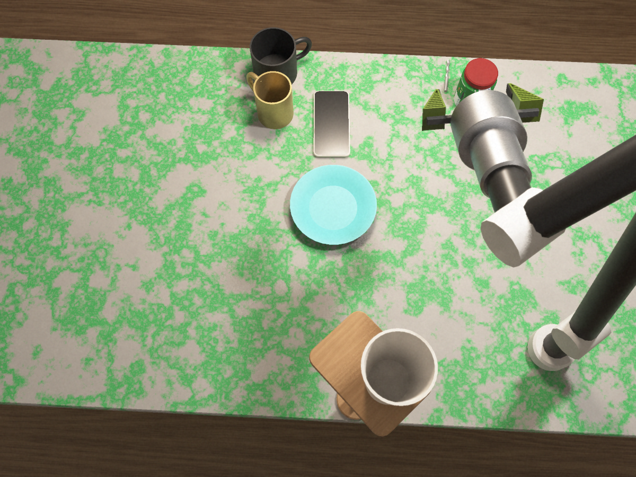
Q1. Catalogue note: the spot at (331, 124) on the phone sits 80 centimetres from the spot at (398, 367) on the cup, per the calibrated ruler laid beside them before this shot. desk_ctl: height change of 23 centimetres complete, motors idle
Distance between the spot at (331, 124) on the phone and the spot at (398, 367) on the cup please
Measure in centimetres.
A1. Measured in 3D, the distance from the spot at (331, 124) on the phone to the spot at (398, 367) on the cup is 80 centimetres.

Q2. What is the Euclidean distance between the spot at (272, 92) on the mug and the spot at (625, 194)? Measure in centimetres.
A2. A straight line from the spot at (272, 92) on the mug to the spot at (625, 194) would be 105.9 centimetres long.

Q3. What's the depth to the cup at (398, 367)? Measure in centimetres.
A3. Measured from the camera, the cup at (398, 367) is 102.7 centimetres away.

